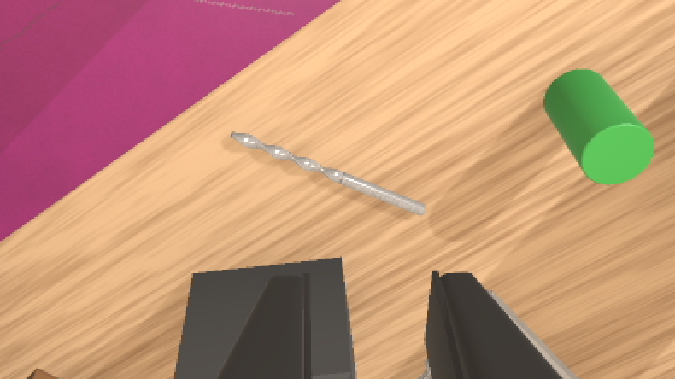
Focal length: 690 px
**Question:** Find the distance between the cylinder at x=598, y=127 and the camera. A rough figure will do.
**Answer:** 7 inches.

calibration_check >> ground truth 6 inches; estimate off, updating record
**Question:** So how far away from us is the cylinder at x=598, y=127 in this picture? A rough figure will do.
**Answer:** 6 inches.

